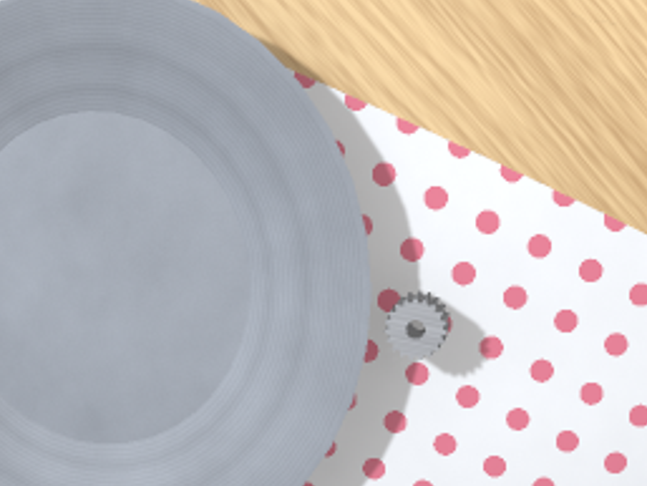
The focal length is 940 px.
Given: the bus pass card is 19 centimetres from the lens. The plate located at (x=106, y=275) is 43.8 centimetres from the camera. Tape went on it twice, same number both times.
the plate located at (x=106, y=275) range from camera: 43.8 centimetres
